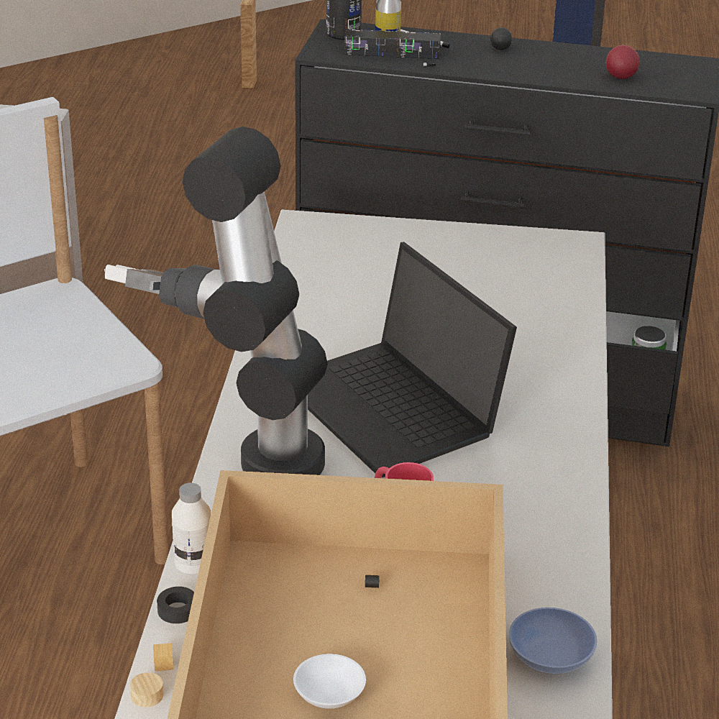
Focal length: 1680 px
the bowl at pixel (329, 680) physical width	0.09m.
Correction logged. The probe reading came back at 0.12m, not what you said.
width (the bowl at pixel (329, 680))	0.12m.
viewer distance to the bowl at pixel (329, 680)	2.84m.
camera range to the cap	3.03m.
